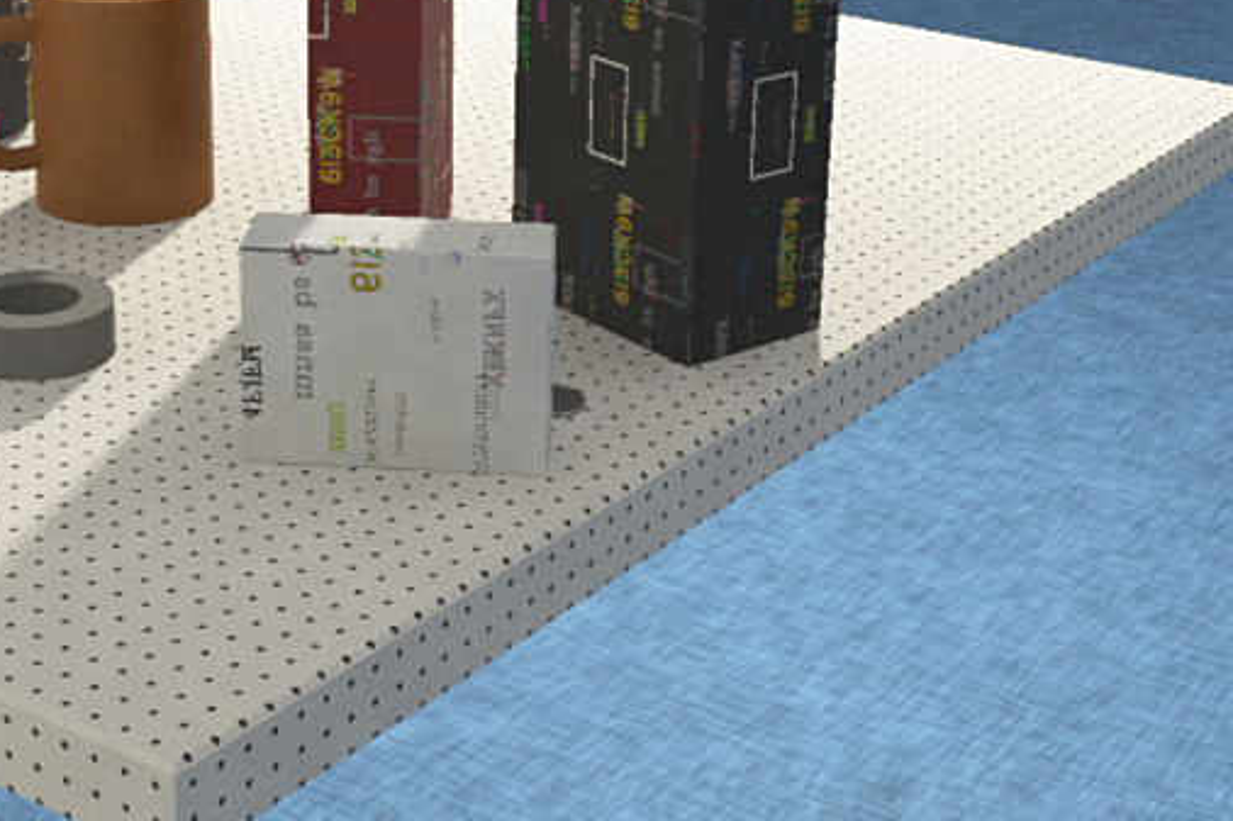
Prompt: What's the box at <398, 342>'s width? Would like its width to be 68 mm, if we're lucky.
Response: 93 mm

